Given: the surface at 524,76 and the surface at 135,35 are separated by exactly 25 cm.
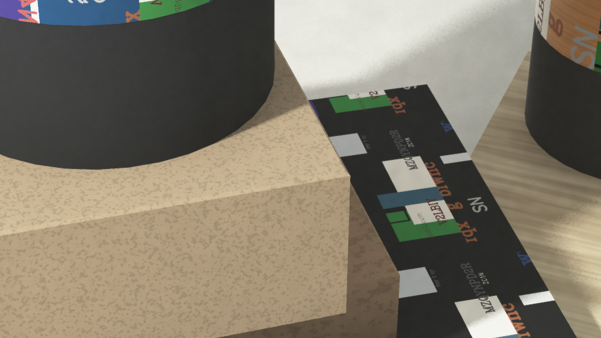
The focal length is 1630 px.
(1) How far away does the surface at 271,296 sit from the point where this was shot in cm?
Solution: 40.7
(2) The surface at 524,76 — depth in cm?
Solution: 59.2
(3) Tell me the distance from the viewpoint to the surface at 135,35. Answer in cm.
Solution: 37.3
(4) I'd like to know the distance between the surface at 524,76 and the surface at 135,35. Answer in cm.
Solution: 25
